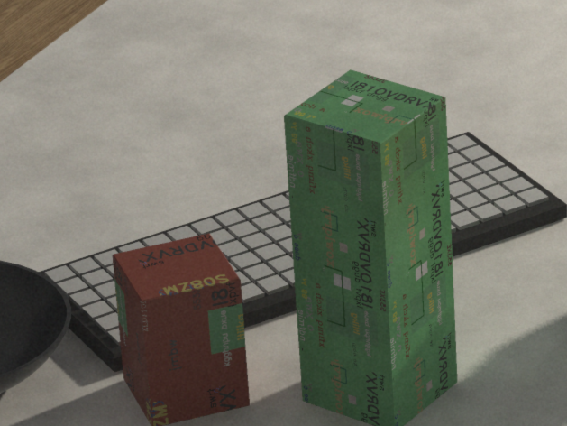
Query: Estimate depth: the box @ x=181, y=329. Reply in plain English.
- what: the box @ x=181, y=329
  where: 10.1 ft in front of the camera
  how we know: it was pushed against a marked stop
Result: That's 10.1 ft.
